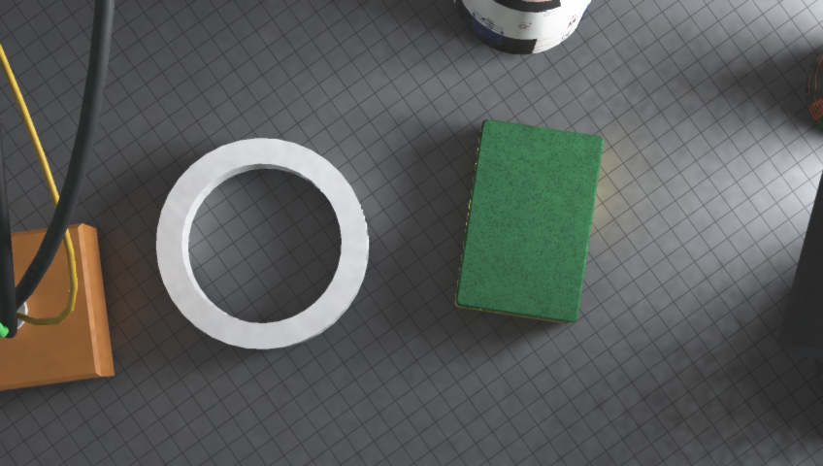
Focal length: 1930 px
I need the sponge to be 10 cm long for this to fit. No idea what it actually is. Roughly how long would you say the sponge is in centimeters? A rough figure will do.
9 cm.
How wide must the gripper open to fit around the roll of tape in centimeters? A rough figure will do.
Around 10 cm, I'd say.
